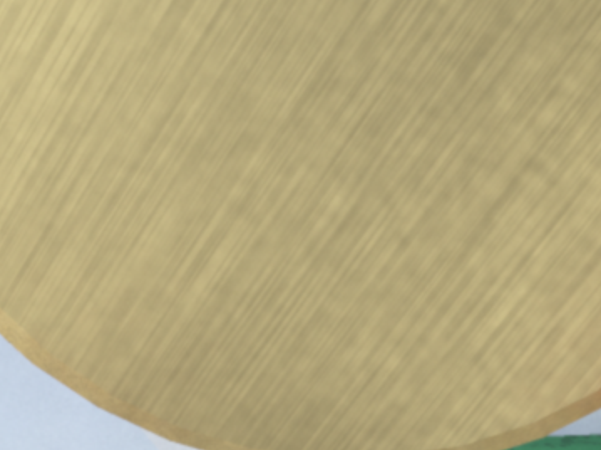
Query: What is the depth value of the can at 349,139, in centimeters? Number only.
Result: 8.1
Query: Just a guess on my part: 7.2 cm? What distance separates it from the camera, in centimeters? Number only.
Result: 8.1
